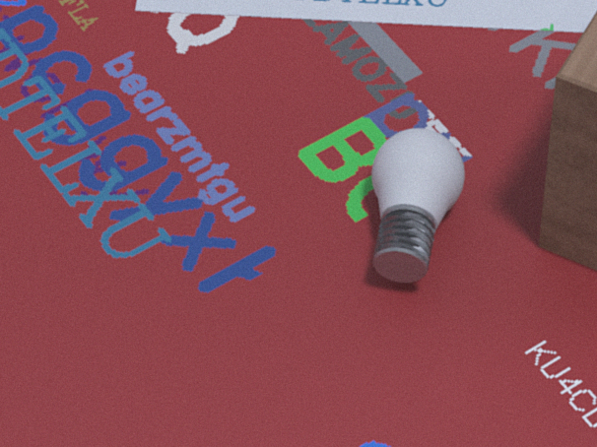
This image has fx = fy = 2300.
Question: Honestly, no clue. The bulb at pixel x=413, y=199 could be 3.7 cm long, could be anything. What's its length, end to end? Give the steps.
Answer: Depth ≈ 56.4 cm
Edge pixels: (417, 128), (420, 279)
Apparent size = √((420 − 417)² + (279 − 128)²) = 151 px
True size = depth × apparent size ÷ focal length = 56.4 × 151 ÷ 2300 = 3.7 cm
